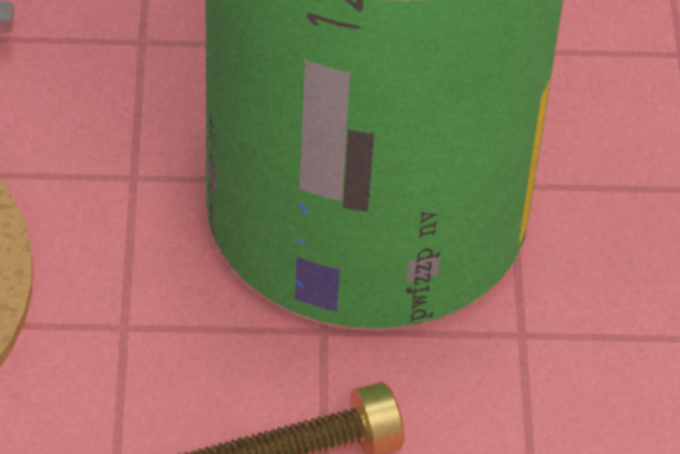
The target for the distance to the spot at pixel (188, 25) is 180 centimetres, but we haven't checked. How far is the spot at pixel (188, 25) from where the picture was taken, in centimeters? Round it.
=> 59 centimetres
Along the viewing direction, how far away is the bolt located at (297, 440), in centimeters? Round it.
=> 50 centimetres
